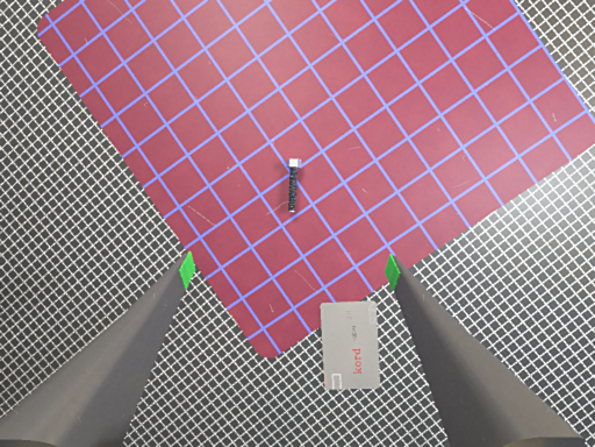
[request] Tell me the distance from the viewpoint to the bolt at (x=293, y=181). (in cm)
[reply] About 23.1 centimetres.
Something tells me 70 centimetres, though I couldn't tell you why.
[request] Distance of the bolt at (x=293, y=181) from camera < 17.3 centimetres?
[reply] no
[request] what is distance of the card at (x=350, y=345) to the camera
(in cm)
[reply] 24.2 centimetres or so.
